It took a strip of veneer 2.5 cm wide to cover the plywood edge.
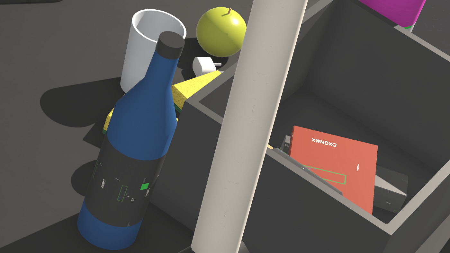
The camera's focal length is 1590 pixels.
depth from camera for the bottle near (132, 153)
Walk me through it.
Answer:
True size ≈ 7.6 cm
Endpoints: (106, 129), (168, 150)
Apparent size = sqrt((168 - 106)^2 + (150 - 129)^2) = 65 px
Distance = focal length * true size / apparent size = 1590 * 7.6 / 65 = 185.9 cm
